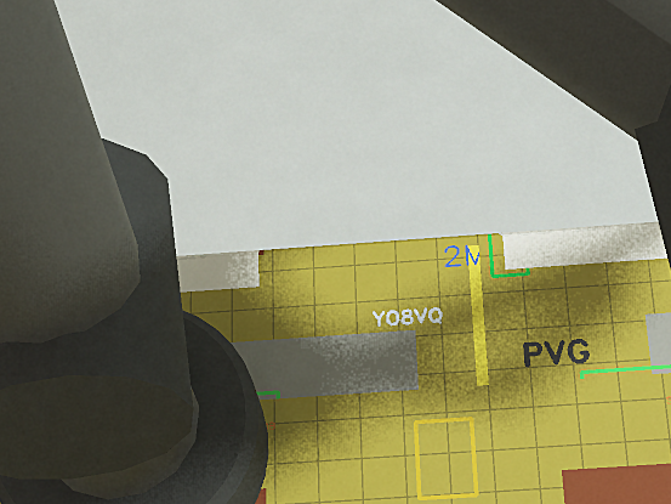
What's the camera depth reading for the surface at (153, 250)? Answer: around 57.3cm
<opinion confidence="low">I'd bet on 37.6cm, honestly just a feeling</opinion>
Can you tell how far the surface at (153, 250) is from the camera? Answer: around 57.3cm
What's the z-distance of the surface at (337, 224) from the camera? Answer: around 176.1cm
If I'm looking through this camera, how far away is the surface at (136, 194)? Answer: around 57.9cm
